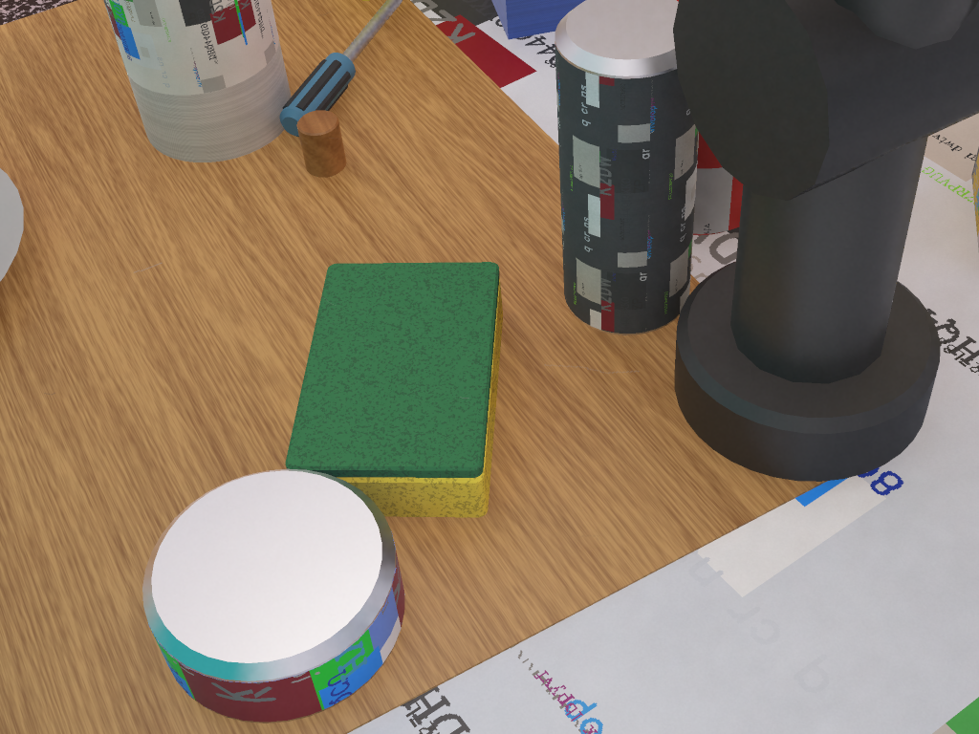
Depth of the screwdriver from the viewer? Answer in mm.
661
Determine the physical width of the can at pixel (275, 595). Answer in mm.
83
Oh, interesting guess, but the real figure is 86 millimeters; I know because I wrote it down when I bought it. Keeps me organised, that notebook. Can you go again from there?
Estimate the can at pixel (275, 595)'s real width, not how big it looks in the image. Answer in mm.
86
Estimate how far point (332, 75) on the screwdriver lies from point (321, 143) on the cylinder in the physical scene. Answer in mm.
65
